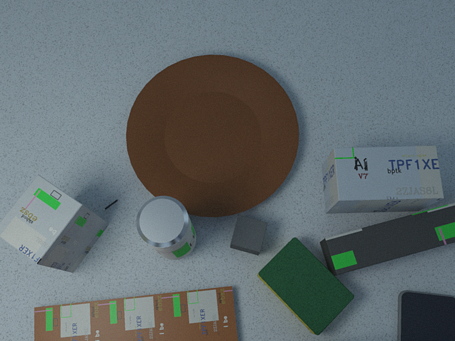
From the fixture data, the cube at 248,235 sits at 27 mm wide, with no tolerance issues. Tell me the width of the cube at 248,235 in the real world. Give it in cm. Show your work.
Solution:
Physical size = 2.7 cm (your figure)
So the width is 2.7 cm.
